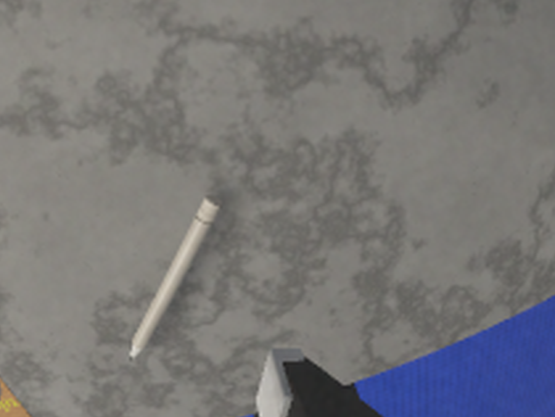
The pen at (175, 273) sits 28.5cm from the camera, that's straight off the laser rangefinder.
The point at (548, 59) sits 28.6cm from the camera.
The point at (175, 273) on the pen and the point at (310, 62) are 14.4cm apart.
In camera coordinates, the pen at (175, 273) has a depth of 28.5cm.
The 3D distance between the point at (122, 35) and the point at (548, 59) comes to 26.7cm.
